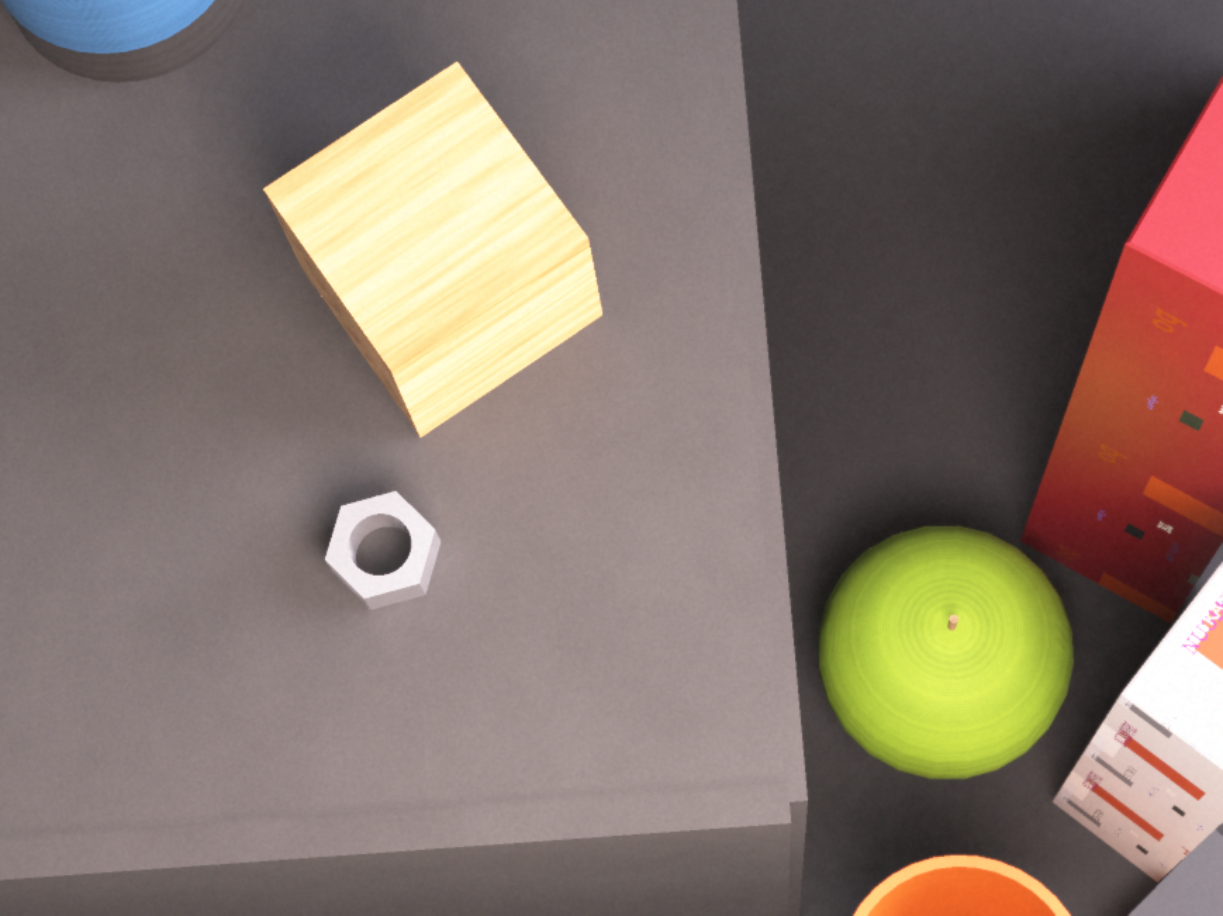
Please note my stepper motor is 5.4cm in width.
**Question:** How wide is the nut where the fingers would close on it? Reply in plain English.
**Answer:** The span of the nut from edge to edge is 2.4cm.

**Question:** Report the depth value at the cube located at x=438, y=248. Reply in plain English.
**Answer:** The z-distance from the camera to the cube located at x=438, y=248 is 51.1cm.

